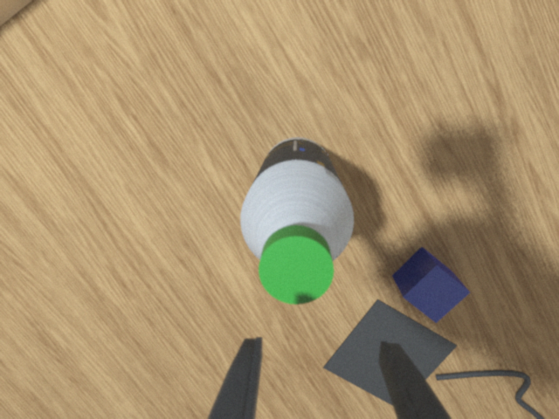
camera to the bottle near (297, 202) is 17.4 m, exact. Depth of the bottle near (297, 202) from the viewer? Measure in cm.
That 17.4 m doesn't fit this picture. I'd estimate 17.4 cm.
